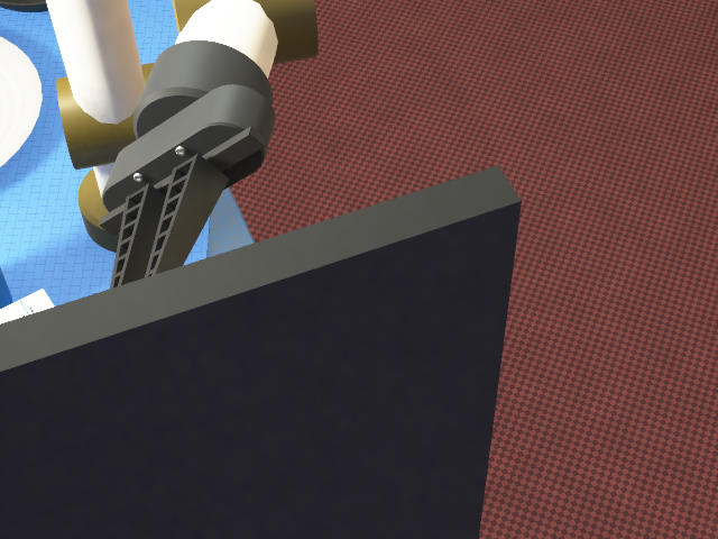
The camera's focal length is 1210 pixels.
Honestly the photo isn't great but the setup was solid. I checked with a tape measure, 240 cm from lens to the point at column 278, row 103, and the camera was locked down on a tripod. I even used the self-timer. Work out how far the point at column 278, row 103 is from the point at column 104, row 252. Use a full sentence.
From the point at column 278, row 103 to the point at column 104, row 252 it is 143.7 cm.
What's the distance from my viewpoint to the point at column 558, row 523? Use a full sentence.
The distance between the lens and the point at column 558, row 523 is 181.7 cm.
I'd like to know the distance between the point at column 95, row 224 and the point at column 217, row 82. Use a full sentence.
The direct distance between the point at column 95, row 224 and the point at column 217, row 82 works out to 39.2 cm.
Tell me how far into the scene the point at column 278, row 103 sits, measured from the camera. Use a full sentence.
In camera coordinates, the point at column 278, row 103 has a depth of 240 cm.
